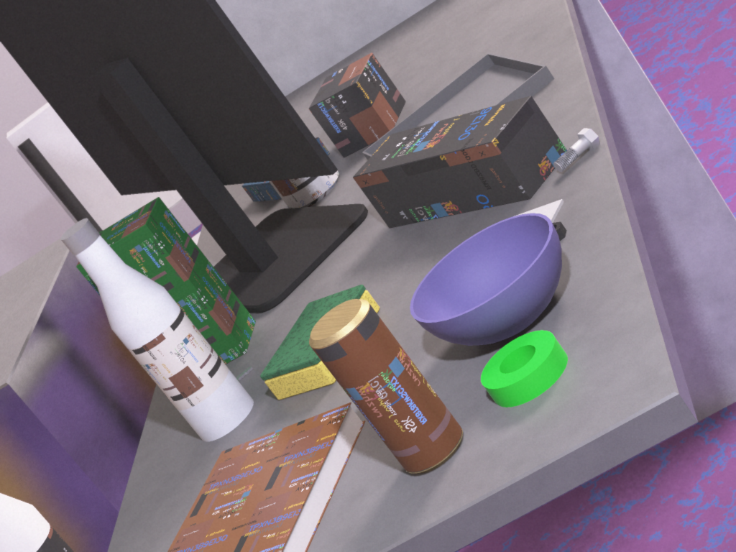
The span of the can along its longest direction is 14 cm.
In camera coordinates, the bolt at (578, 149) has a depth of 153.8 cm.
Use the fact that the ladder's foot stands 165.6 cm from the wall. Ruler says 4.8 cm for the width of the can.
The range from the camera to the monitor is 159.8 cm.
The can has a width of 4.8 cm.
